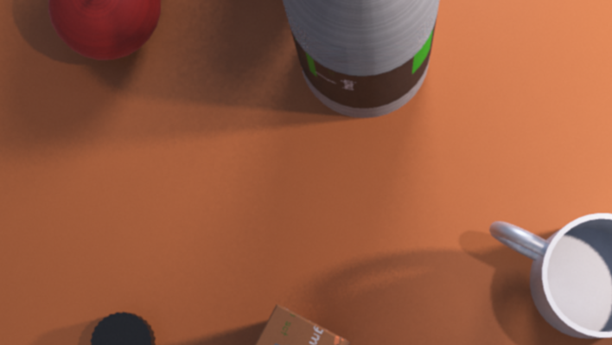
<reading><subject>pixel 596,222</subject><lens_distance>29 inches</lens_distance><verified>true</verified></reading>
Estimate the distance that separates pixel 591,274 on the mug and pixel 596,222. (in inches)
about 1.7 inches
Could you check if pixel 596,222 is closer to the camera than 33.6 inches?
yes
